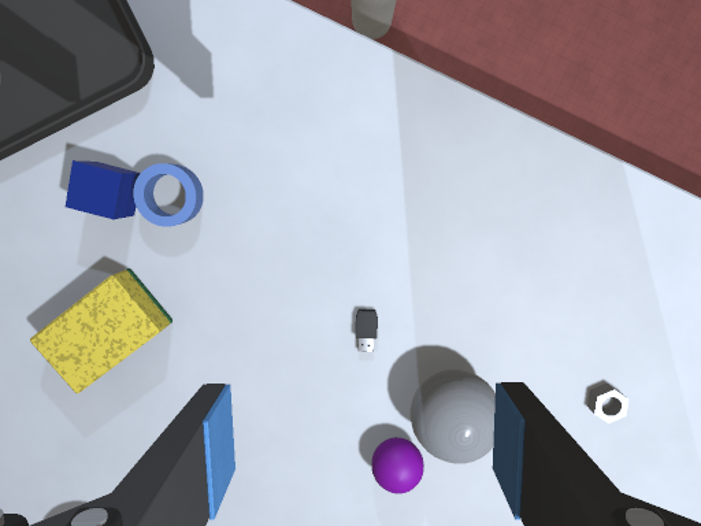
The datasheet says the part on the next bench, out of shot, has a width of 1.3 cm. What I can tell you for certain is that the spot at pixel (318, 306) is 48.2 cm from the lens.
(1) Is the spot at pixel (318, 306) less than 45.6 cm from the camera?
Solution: no
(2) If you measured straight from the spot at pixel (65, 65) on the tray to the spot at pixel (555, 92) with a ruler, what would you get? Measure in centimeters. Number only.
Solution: 124.1
